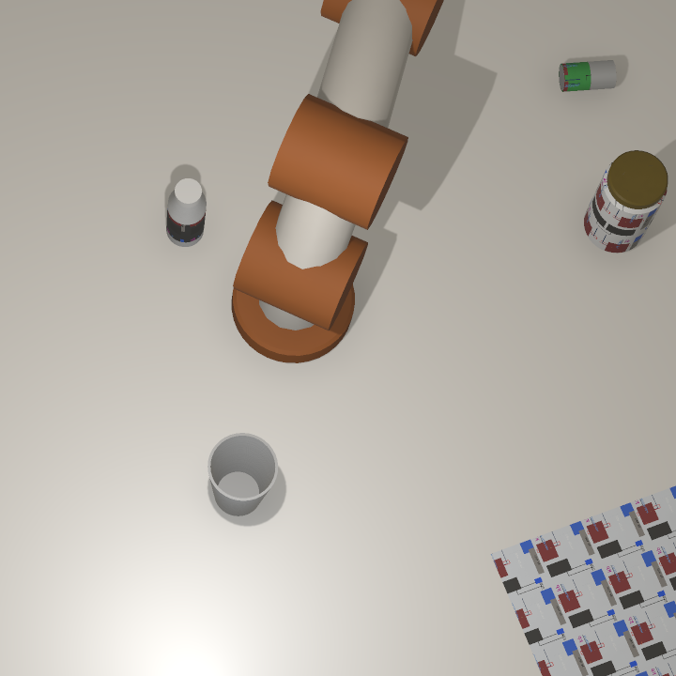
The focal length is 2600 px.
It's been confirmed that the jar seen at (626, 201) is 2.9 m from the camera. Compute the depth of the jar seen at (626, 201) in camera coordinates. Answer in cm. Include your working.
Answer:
Depth = 290.0 cm (from the question)
So the depth is 290.0 cm.
